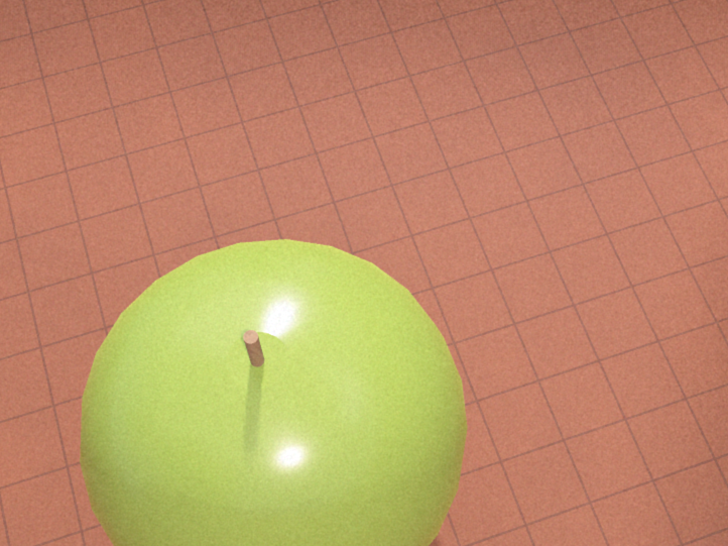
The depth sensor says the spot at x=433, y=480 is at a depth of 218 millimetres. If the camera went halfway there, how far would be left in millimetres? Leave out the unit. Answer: 109
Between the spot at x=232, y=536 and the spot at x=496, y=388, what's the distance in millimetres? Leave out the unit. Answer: 93
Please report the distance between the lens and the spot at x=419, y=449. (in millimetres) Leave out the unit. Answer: 214
